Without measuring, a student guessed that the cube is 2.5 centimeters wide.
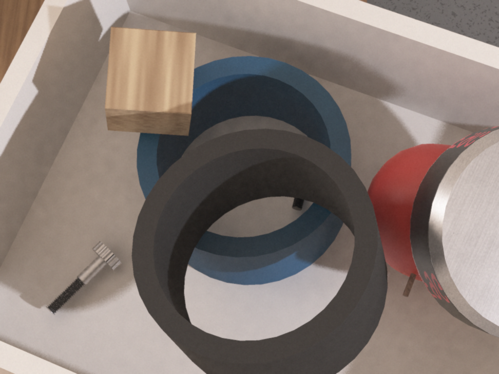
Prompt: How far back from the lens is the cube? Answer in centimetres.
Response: 45

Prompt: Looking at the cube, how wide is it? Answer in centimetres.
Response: 3.5

